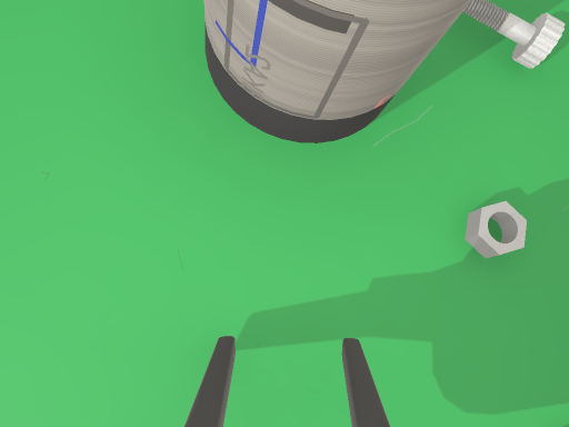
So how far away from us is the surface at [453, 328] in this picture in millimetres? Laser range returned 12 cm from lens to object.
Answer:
120 mm
